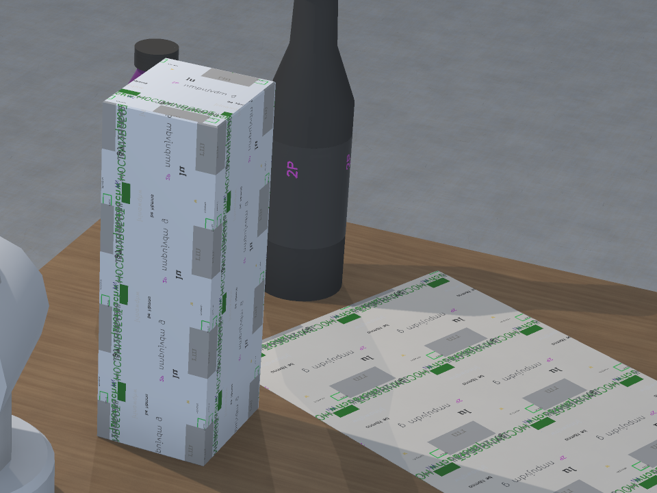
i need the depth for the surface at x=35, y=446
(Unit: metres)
1.31 metres

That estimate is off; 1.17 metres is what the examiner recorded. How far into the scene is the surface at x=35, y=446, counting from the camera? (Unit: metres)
1.17 metres

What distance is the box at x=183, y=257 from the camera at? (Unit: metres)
1.17 metres

